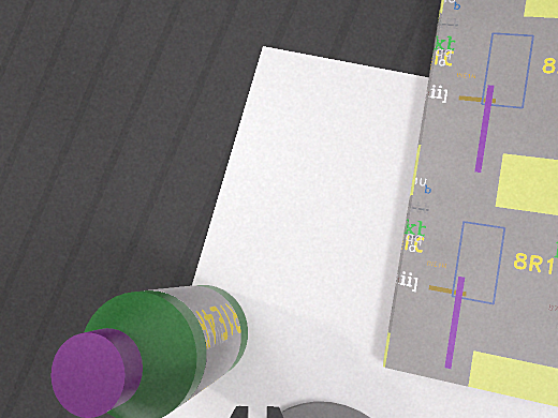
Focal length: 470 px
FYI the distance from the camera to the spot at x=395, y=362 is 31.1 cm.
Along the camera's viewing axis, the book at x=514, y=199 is 30.9 cm out.
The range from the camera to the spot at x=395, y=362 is 31.1 cm.
